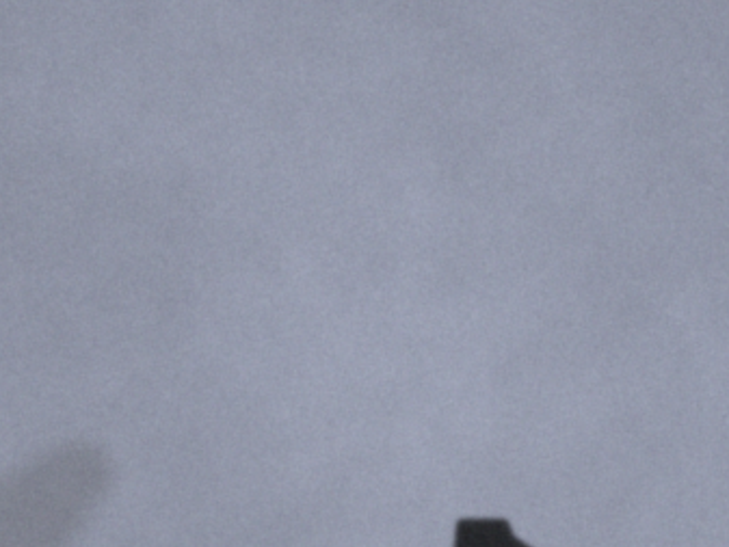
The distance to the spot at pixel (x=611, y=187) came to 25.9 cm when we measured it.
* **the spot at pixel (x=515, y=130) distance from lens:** 25 cm
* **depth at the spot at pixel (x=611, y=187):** 25.9 cm
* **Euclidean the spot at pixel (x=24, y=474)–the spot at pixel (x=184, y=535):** 4.4 cm
